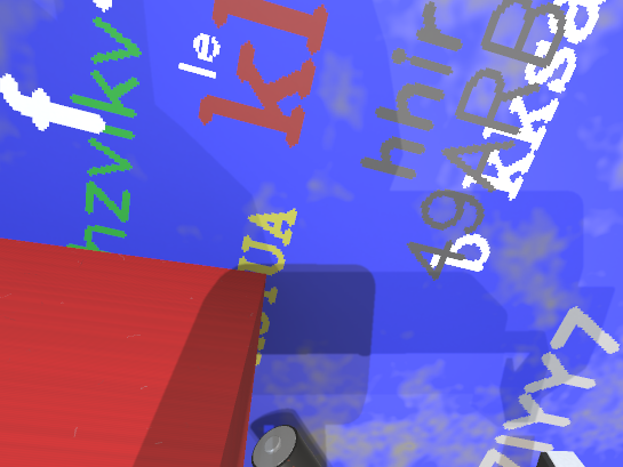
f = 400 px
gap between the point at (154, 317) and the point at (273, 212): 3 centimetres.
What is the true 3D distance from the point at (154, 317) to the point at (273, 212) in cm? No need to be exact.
3 centimetres
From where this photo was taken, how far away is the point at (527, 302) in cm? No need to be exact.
The depth is 9 centimetres.
